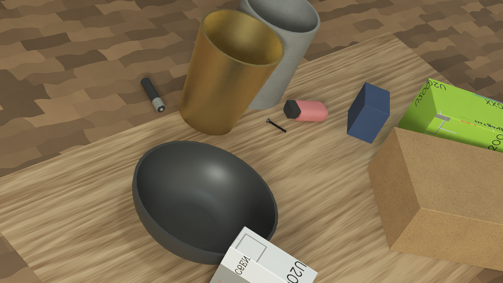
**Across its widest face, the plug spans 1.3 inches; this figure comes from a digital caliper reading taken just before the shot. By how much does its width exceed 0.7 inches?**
0.6 inches.

